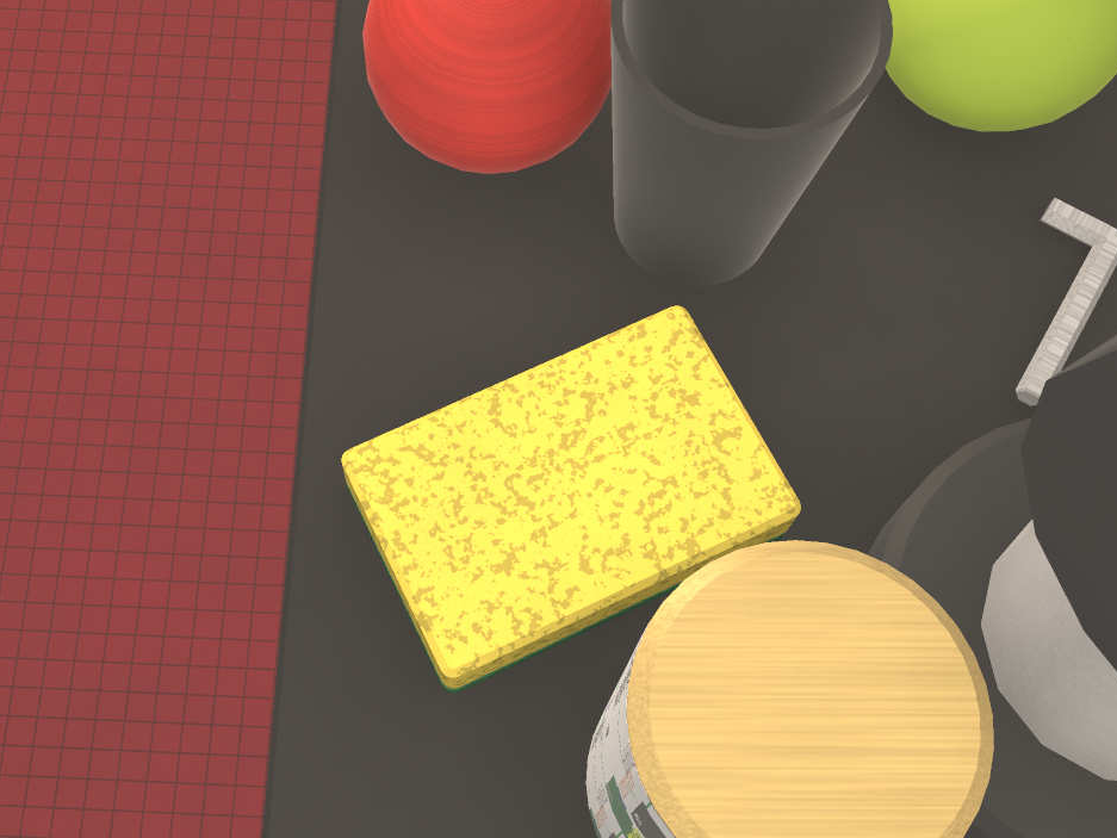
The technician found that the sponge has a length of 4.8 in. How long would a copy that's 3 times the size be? 14.4 in.
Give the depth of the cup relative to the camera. 18.7 in.
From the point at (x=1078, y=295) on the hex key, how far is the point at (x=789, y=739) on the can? 9.6 in.
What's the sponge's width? 3.2 in.
